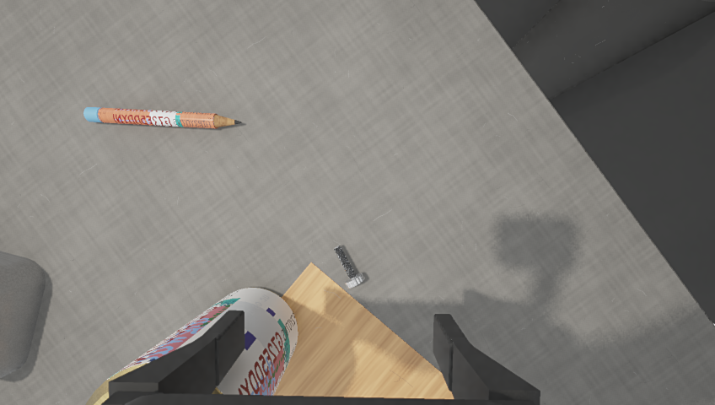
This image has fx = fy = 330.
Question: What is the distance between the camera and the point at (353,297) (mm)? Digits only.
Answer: 249

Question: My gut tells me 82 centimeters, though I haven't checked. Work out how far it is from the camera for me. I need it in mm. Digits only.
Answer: 249

